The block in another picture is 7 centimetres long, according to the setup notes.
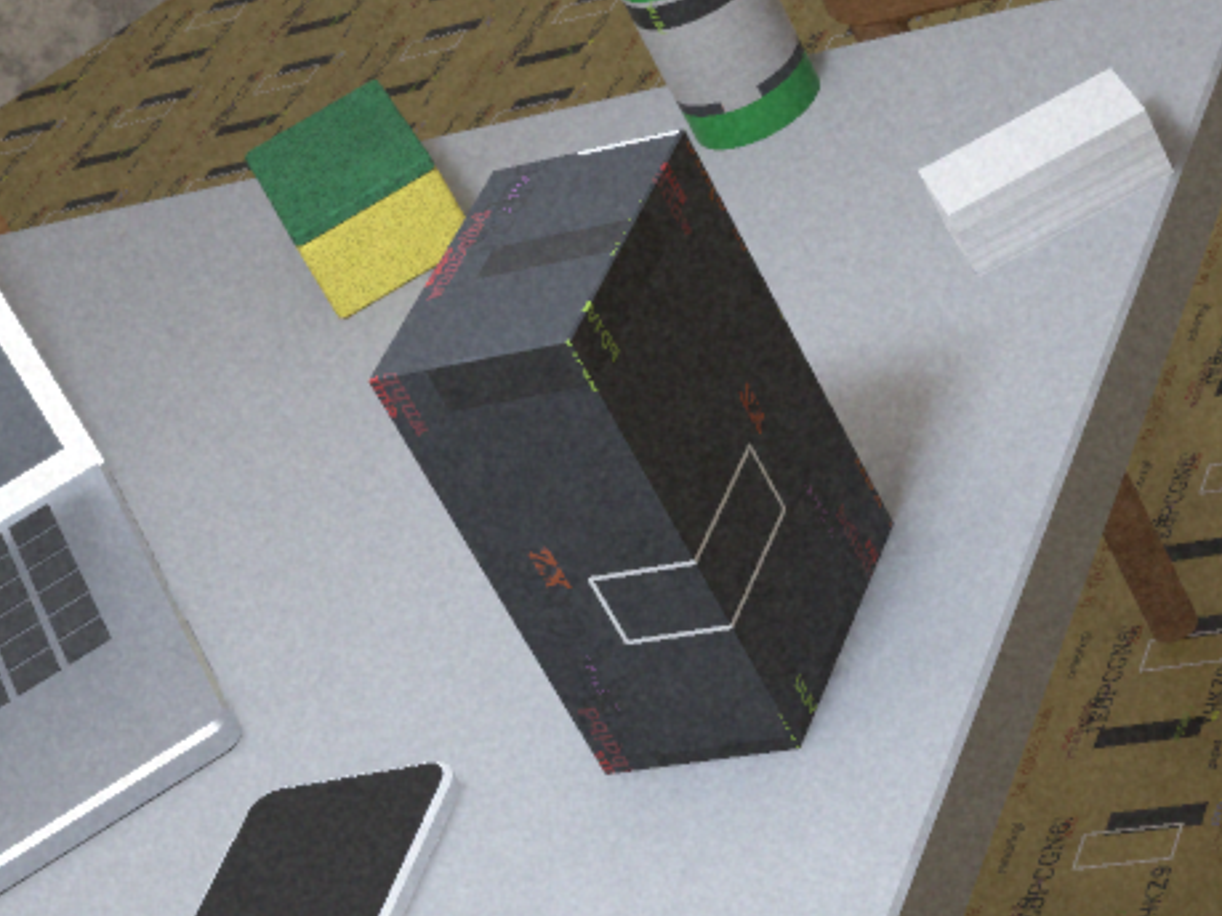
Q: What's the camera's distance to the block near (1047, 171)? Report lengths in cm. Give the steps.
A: Real size ≈ 7.3 cm
Edge pixels: (946, 225), (1148, 117)
Apparent size = √((1148 − 946)² + (225 − 117)²) = 229 px
Focal length ≈ 3920 px
Distance = focal length × real size / apparent size = 3920 × 7.3 / 229 = 125.0 cm
